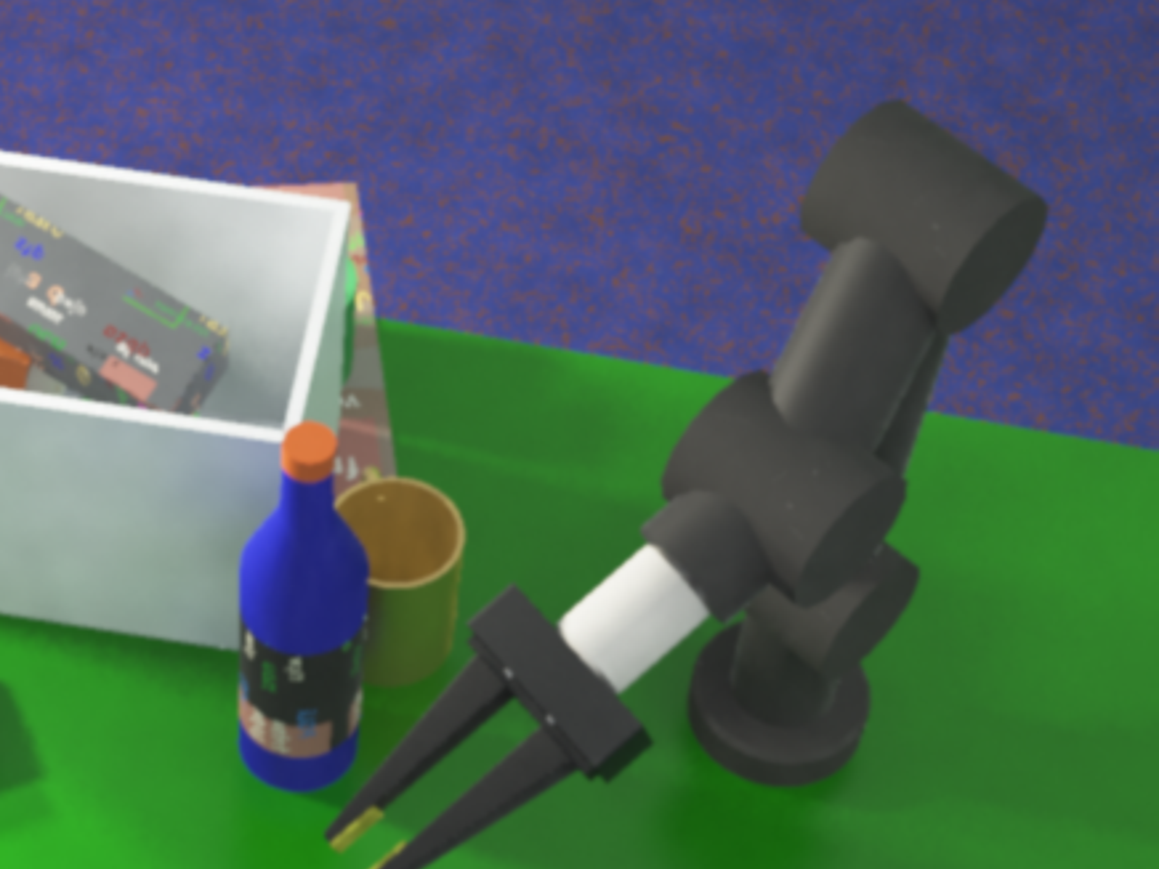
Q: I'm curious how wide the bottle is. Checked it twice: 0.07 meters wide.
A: 0.07 meters
